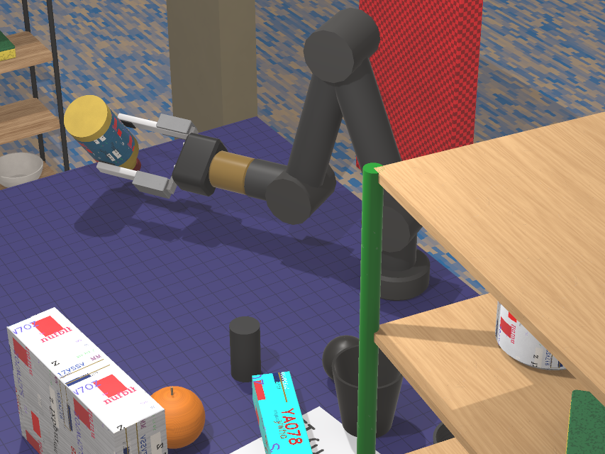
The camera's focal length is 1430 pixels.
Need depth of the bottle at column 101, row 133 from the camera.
The bottle at column 101, row 133 sits about 1.89 m away.

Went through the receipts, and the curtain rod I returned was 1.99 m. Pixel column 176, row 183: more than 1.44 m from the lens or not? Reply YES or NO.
YES

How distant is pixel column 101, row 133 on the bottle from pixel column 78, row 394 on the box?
Around 0.55 m, point to point.

